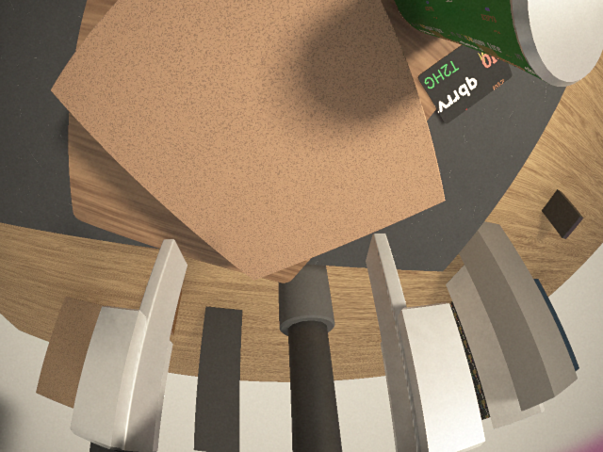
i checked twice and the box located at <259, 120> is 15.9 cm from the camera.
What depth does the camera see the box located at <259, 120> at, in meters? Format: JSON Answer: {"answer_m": 0.159}
